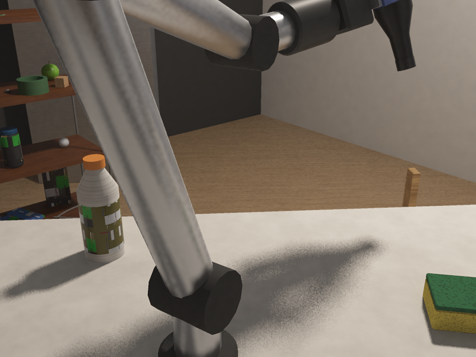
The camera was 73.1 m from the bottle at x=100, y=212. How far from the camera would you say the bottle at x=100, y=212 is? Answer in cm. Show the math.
73.1 m can't be right, so I'll go by the picture.
Physical span: about 5.8 cm
Edges: (79, 211), (120, 206)
Apparent span = sqrt((120 - 79)^2 + (211 - 206)^2) = 41 px
Focal length: about 500 px
Depth = focal length * physical span / apparent span = 500 * 5.8 / 41 = 70.7 cm
